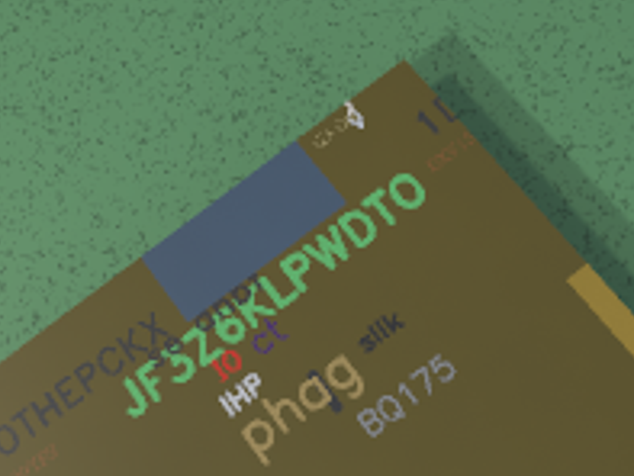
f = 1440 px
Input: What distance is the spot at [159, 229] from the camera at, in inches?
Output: 15.3
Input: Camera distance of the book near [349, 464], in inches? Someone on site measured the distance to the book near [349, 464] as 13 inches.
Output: 13
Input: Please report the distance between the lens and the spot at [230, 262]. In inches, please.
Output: 13.7
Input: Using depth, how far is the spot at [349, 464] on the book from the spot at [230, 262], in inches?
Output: 2.2
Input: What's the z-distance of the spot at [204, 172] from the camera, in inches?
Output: 14.5
